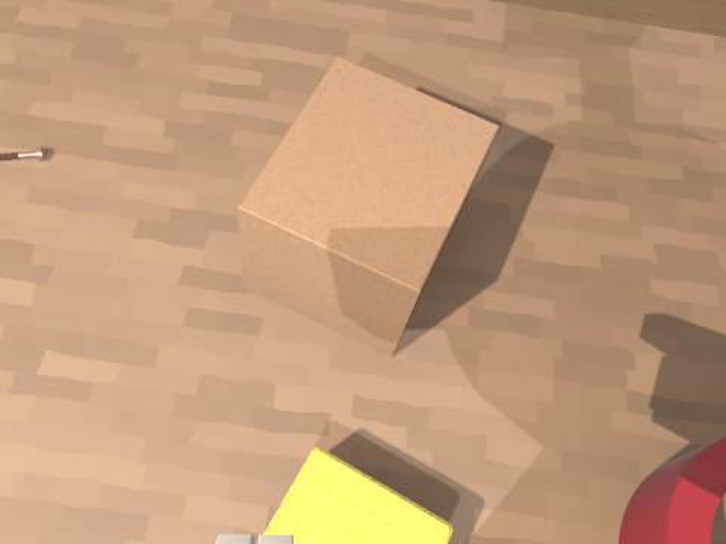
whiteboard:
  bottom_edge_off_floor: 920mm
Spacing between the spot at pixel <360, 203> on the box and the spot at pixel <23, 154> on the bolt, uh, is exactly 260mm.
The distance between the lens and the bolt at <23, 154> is 505mm.
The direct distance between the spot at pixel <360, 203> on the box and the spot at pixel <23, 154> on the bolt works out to 260mm.
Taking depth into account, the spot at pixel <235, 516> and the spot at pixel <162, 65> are 344mm apart.
